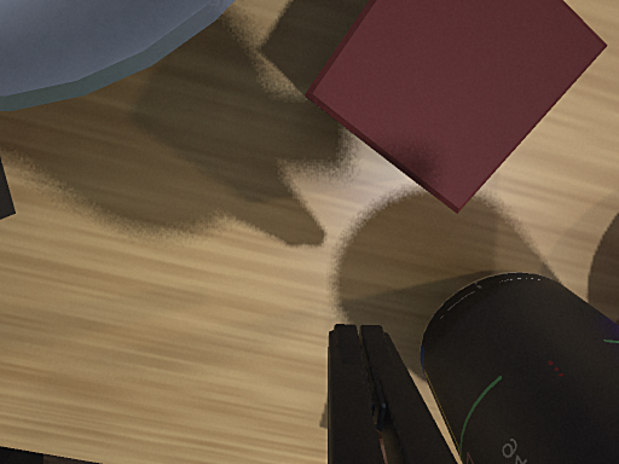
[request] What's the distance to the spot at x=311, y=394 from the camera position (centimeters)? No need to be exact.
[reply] 16 centimeters.
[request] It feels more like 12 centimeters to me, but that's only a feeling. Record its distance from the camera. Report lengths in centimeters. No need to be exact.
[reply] 16 centimeters.
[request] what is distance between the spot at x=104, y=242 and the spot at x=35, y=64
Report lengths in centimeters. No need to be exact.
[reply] 7 centimeters.
